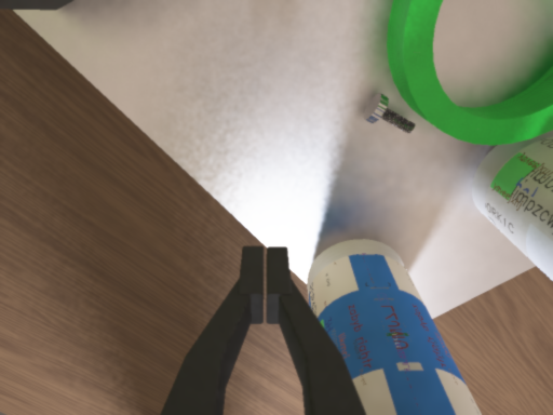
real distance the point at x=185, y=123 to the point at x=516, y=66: 0.17 metres
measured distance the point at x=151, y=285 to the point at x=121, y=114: 0.12 metres
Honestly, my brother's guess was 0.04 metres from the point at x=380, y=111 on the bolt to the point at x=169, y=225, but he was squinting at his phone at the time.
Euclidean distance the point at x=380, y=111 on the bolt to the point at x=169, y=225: 0.14 metres
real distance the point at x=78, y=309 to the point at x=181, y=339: 0.08 metres
